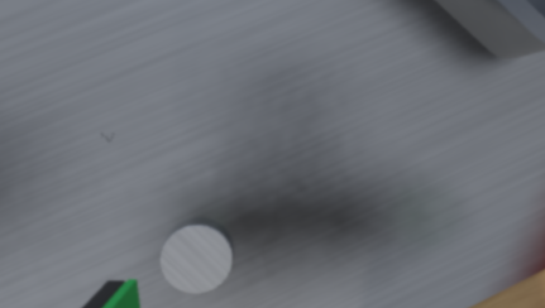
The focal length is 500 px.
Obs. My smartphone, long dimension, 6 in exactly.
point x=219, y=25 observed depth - 6.3 in
